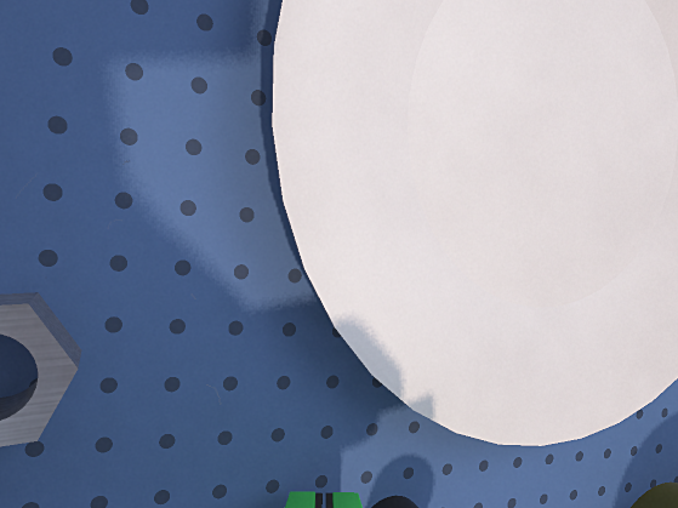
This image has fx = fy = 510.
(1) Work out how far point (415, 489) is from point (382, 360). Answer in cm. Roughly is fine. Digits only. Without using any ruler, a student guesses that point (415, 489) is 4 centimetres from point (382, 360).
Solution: 6
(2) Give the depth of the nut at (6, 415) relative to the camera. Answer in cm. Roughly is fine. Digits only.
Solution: 11
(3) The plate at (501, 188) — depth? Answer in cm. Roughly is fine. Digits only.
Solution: 18
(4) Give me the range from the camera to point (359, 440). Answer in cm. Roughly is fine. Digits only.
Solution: 17
